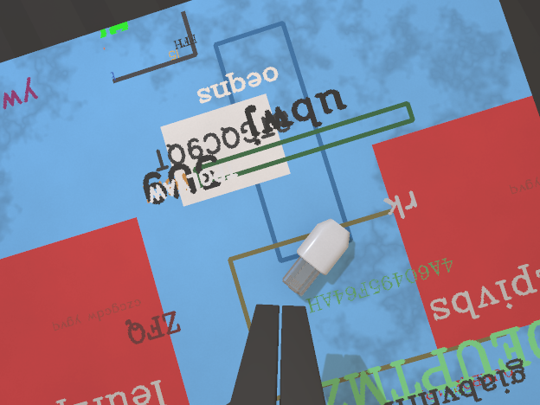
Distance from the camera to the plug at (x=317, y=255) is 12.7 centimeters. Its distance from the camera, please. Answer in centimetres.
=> 12.7
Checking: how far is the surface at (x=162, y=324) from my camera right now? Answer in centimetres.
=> 14
